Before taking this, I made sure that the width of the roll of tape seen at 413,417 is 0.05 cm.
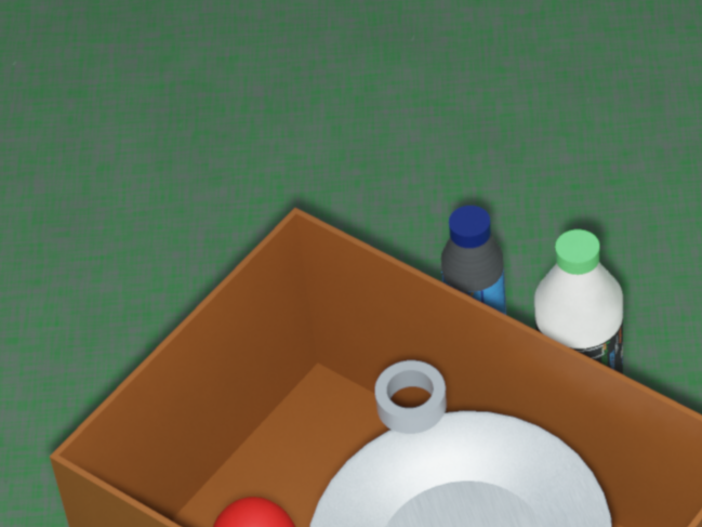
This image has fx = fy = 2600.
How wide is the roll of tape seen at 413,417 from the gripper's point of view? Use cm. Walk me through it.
0.05 cm can't be right, so I'll go by the picture.
Distance ≈ 176.0 cm
Edges: (375, 397), (445, 397)
Apparent span = 445 − 375 = 70 px
Actual span = distance × apparent span ÷ focal length = 176.0 × 70 ÷ 2600 = 4.7 cm
